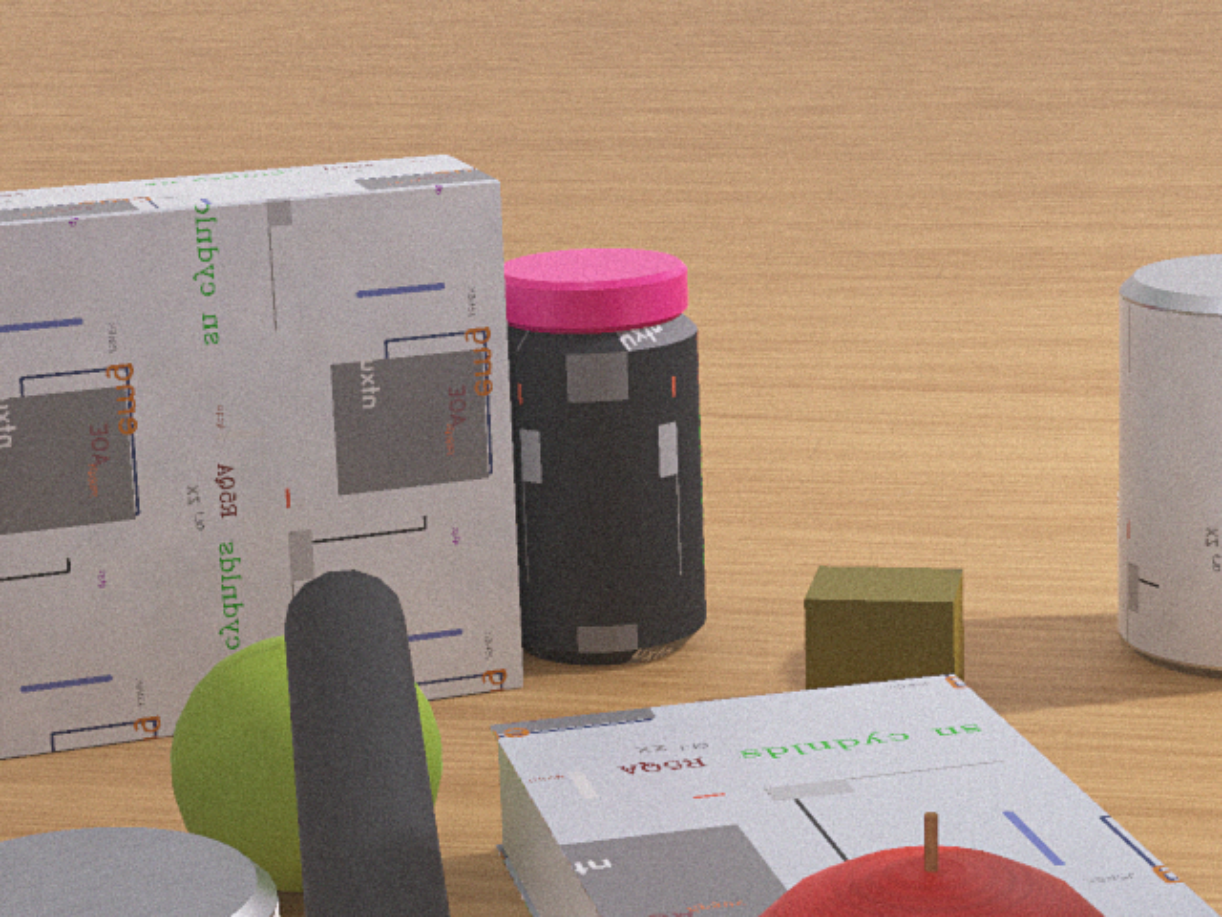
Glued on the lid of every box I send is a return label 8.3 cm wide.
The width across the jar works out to 5.5 cm.
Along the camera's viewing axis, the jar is 87.2 cm out.
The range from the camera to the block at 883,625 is 82.4 cm.
